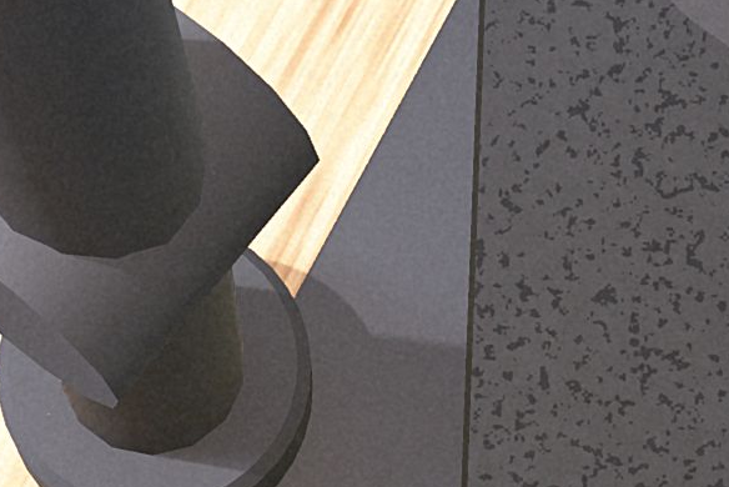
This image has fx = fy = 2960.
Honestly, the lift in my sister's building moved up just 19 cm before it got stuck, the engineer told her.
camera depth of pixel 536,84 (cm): 166.5
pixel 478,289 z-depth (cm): 162.9
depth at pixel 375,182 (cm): 93.6
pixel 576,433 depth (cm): 160.5
